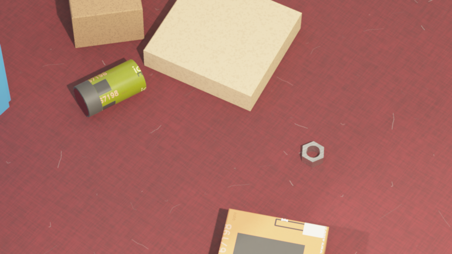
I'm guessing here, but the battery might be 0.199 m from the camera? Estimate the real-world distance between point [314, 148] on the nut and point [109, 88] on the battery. About 0.162 m.
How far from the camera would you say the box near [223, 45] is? About 1.193 m.
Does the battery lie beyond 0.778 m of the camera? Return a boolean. True
